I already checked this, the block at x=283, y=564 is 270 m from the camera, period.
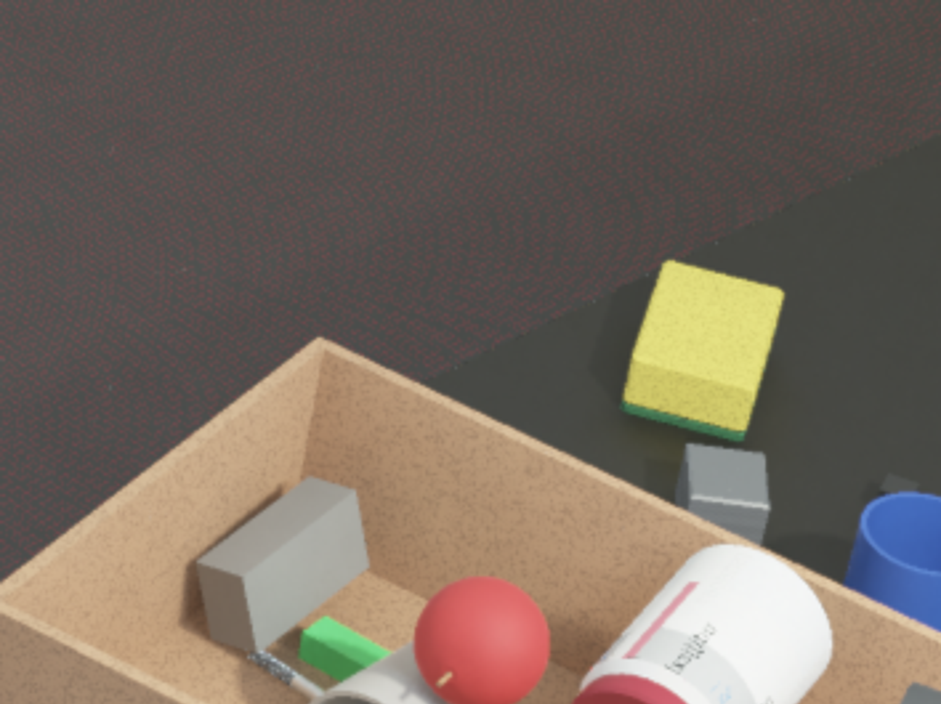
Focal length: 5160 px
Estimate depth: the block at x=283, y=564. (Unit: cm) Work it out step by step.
270 m can't be right, so I'll go by the picture.
Actual size ≈ 9.7 cm
Edges: (208, 621), (358, 507)
Apparent size = √((358 - 208)² + (621 - 507)²) = 188 px
Depth = focal length × actual size / apparent size = 5160 × 9.7 / 188 = 266.2 cm
